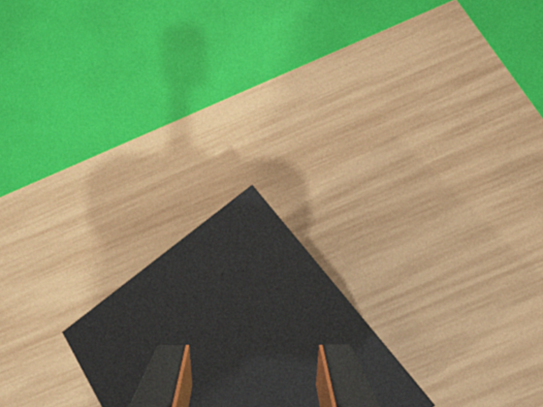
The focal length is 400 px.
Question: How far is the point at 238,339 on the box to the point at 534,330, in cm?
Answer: About 18 cm, straight-line.

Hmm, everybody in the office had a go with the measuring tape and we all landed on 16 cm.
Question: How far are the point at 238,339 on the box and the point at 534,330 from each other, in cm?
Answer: It's 16 cm.

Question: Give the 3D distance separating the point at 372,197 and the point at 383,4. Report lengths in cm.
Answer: It comes to 14 cm.

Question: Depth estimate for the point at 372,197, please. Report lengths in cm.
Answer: That's 24.2 cm.

